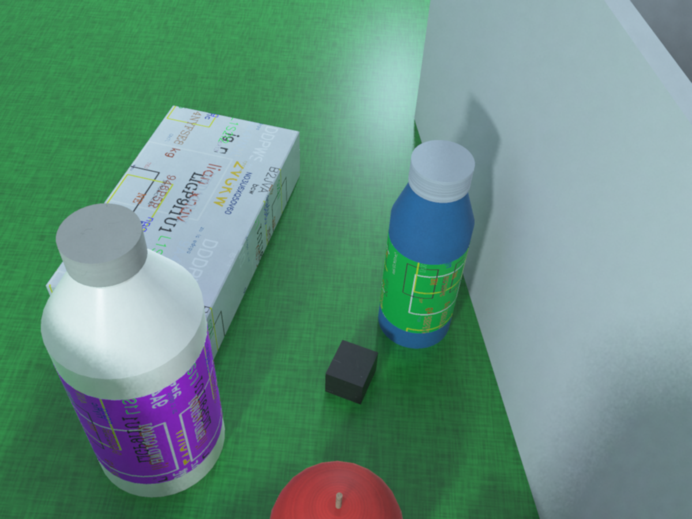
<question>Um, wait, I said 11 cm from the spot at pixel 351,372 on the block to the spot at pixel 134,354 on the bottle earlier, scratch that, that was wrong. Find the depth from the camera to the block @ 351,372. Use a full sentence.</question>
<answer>Along the camera's viewing axis, the block @ 351,372 is 39 cm out.</answer>
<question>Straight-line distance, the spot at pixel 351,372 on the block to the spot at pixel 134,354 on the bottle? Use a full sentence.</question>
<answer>Going straight from the spot at pixel 351,372 on the block to the spot at pixel 134,354 on the bottle covers 14.2 cm.</answer>
